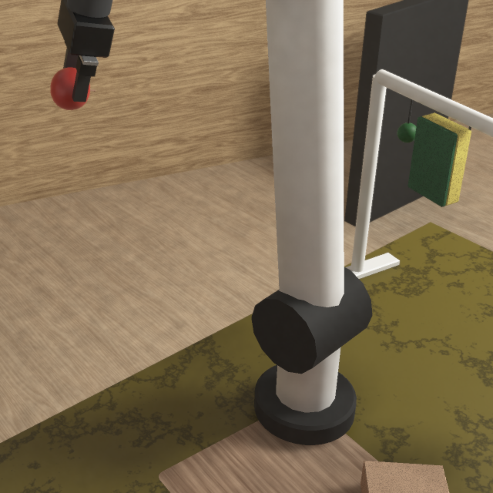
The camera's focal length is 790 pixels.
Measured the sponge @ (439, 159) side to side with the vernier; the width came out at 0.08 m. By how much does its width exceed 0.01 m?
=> That would be 0.07 m.
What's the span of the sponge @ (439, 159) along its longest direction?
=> 0.12 m end to end.
